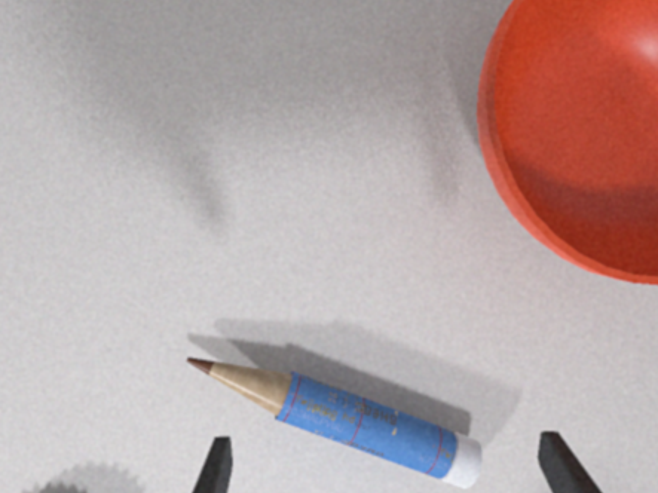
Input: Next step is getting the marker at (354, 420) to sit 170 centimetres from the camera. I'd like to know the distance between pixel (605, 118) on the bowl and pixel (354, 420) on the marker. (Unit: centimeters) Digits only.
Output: 16.5
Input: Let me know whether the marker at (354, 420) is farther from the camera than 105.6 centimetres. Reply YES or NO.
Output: NO.
